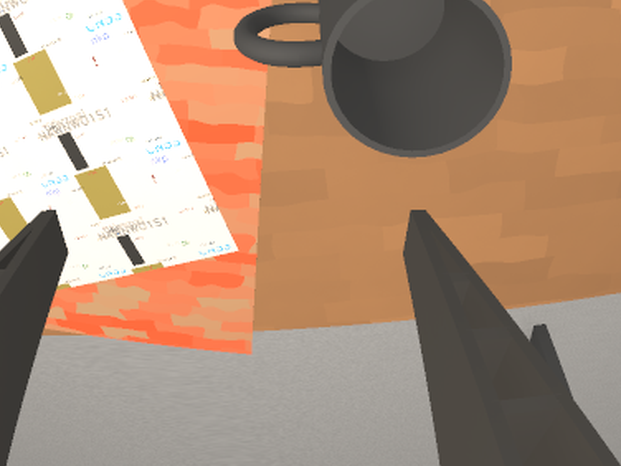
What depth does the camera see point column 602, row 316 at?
56.3 inches
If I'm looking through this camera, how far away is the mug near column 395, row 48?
10.9 inches
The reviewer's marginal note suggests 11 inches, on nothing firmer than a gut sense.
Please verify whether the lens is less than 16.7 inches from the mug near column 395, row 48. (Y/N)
Y
